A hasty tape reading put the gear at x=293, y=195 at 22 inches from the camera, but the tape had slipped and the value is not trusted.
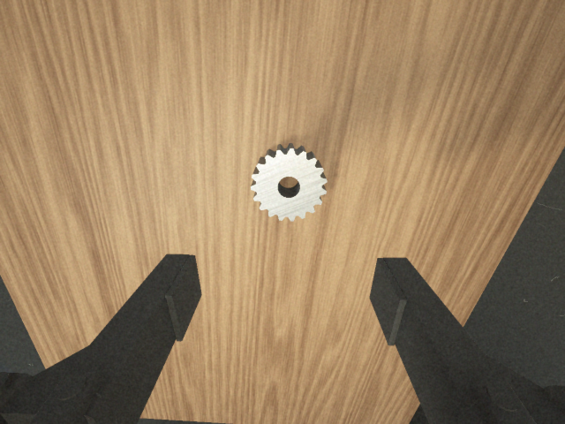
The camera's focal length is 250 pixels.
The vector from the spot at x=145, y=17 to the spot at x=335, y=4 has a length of 4.2 inches.
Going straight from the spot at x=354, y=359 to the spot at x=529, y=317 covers 6.7 inches.
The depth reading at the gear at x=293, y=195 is 6.7 inches.
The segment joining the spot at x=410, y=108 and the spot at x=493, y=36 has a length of 2.2 inches.
